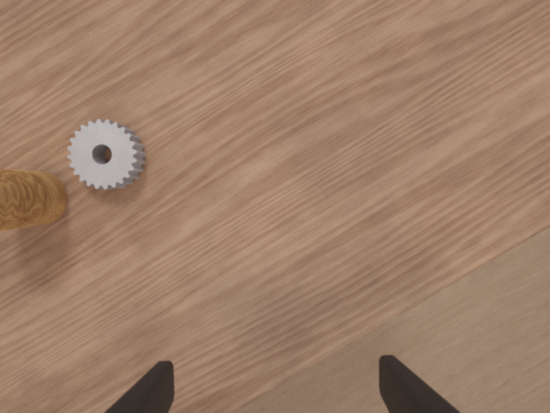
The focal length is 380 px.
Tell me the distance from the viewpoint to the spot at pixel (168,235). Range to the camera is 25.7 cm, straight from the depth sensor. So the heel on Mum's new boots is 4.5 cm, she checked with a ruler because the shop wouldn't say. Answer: Depth: 25.7 cm.
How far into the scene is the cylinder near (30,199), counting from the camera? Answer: 21.6 cm from the camera.
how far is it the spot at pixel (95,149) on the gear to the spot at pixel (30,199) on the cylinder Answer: Straight line: 4.8 cm.
